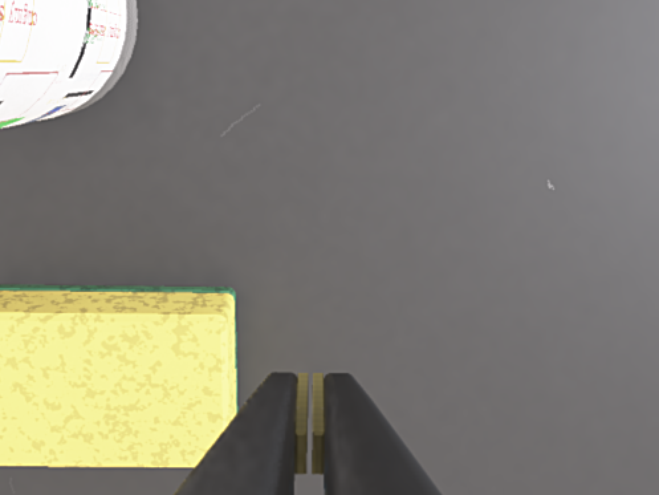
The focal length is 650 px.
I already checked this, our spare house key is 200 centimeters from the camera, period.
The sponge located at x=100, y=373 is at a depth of 21.6 centimeters.
